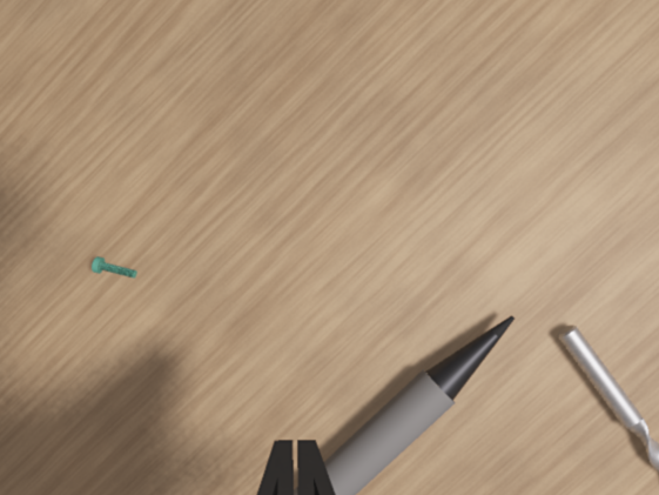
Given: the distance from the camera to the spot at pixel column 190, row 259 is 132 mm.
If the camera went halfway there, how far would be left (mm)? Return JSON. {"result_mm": 66}
